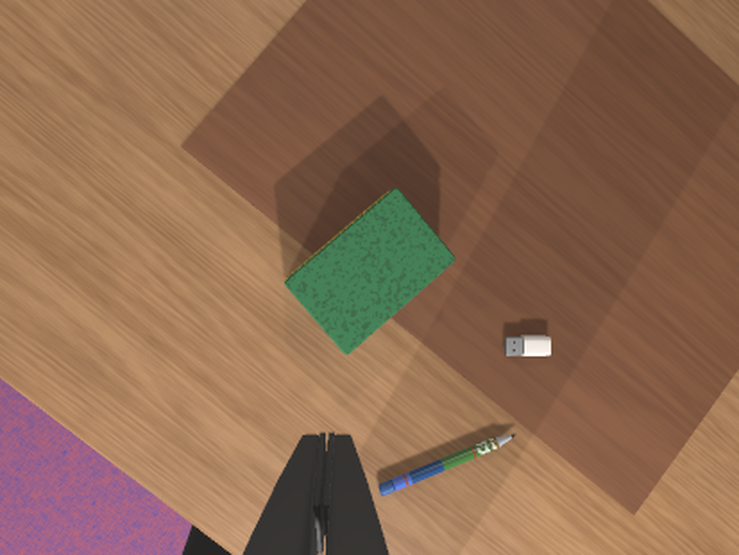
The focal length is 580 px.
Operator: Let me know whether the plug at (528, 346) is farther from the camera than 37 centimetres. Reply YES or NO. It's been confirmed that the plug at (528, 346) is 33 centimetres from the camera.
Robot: NO
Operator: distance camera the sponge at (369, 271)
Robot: approximately 29 centimetres
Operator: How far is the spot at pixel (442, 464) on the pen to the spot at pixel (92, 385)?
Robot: approximately 19 centimetres
